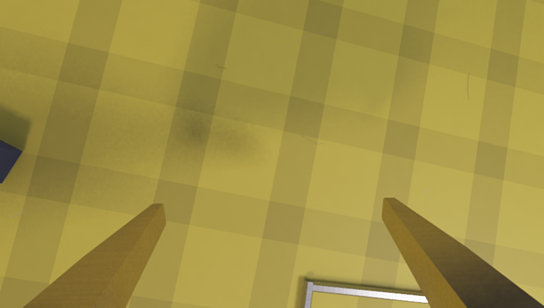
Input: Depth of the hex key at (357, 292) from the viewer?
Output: 176 mm or so.
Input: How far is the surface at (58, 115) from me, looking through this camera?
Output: I'd say 165 mm.
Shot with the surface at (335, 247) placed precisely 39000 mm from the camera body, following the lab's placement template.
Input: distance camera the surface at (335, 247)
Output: I think there's been a mix-up: it looks like 181 mm, not 39000 mm.
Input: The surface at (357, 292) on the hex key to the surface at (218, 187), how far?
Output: Straight line: 91 mm.
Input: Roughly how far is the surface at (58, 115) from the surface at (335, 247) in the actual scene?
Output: I'd say 156 mm.
